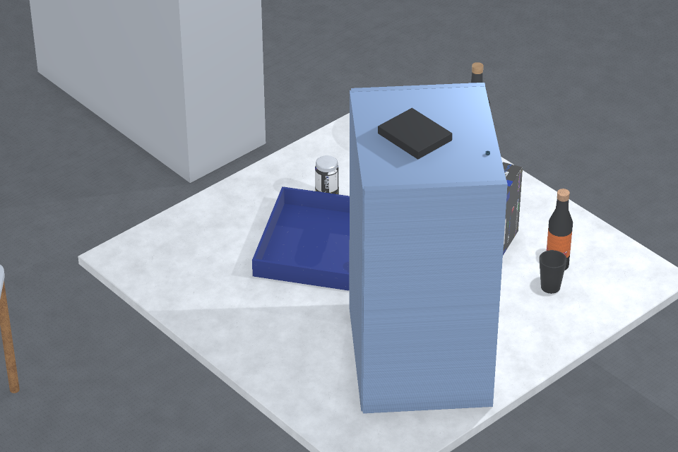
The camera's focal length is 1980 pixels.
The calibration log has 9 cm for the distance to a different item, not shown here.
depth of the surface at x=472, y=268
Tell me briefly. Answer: Estimated at 434 cm.
